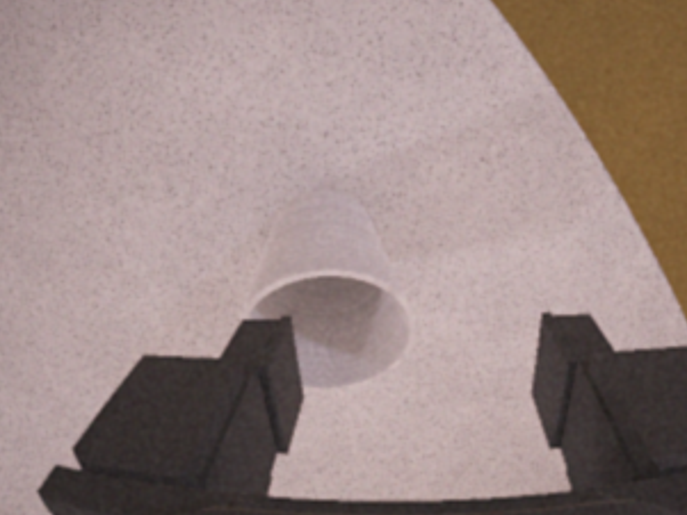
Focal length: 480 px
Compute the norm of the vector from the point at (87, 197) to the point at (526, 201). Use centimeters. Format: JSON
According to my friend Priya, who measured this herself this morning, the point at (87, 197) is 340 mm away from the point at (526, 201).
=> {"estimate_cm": 34}
